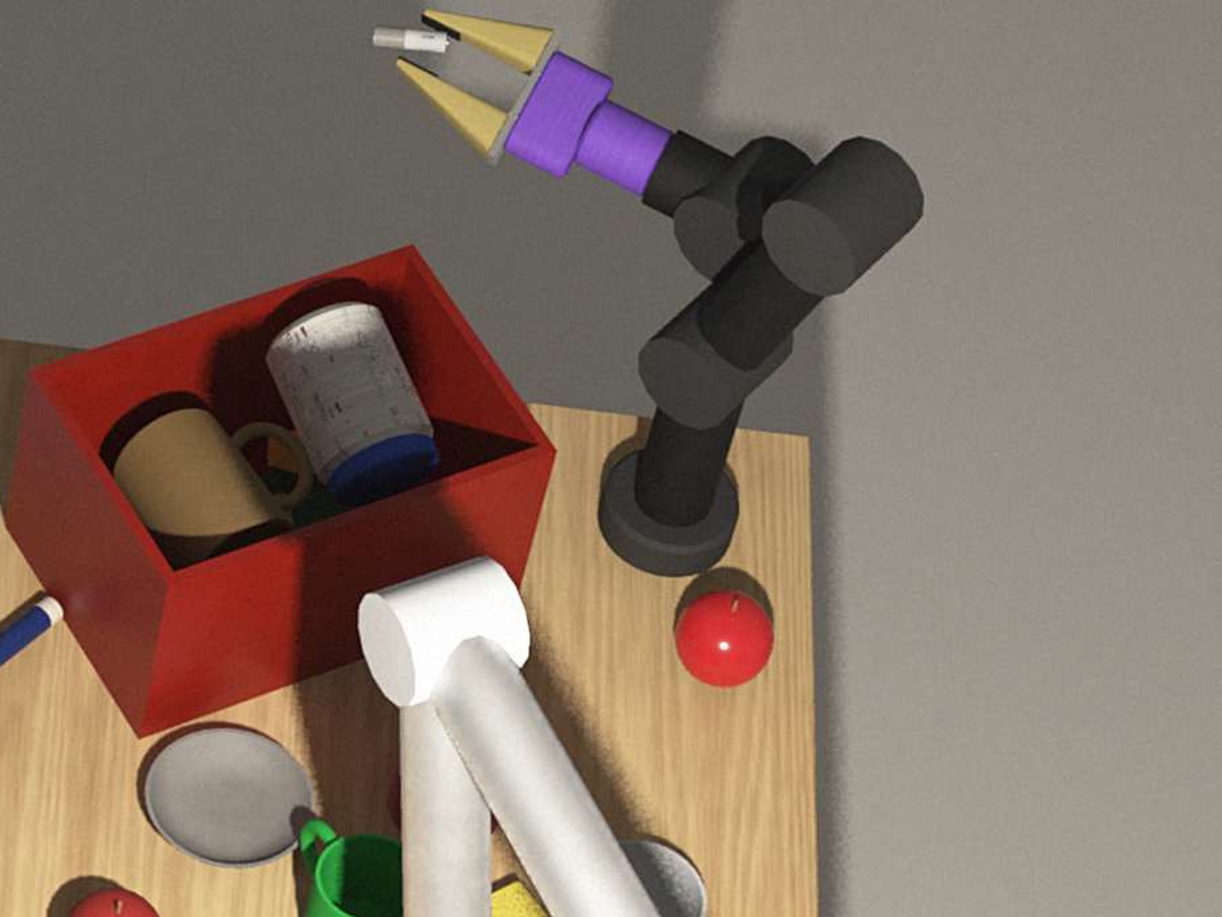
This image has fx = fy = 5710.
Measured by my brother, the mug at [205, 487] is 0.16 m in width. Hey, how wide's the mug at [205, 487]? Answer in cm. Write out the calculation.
Real size: about 16.0 cm (from the question)
Answer: 16.0 cm
